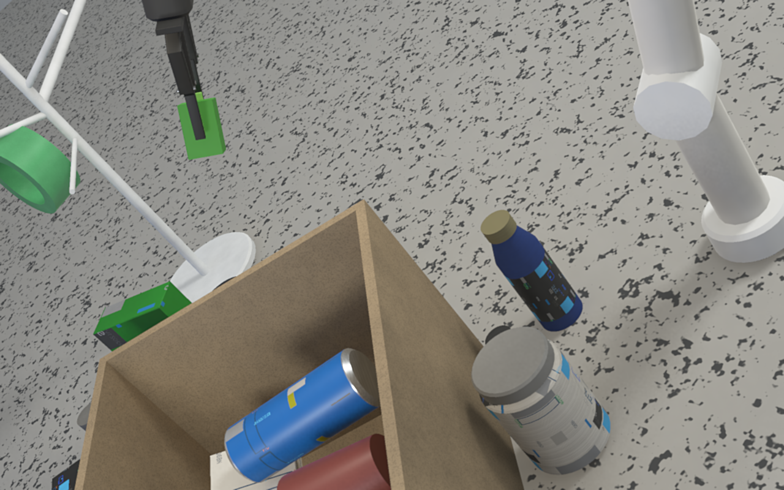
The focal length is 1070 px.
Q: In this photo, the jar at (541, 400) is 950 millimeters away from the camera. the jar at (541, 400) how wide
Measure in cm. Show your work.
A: Depth = 95.0 cm (from the question)
Edges: (504, 429), (577, 372)
Apparent span = sqrt((577 - 504)^2 + (429 - 372)^2) = 93 px
Real span = depth * apparent span / focal length = 95.0 * 93 / 1070 = 8.3 cm
